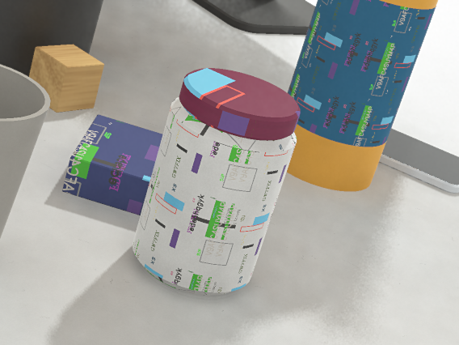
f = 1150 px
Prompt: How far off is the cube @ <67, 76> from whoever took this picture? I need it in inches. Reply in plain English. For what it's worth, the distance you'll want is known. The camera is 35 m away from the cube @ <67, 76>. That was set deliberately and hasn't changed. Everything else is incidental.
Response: Roughly 35 inches. The 35 m figure must have the wrong number or unit.

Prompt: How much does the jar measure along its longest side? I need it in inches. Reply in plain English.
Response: close to 5.4 inches

